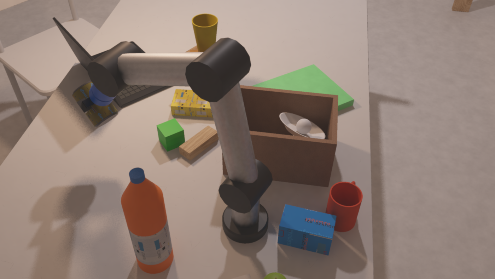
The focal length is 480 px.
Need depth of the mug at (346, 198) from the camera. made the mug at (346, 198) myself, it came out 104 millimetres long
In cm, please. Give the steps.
Actual size ≈ 10.4 cm (as stated)
Edges: (338, 231), (348, 182)
Apparent size = √((348 - 338)² + (231 - 182)²) = 50 px
Distance = focal length · actual size / apparent size = 480 · 10.4 / 50 = 99.8 cm
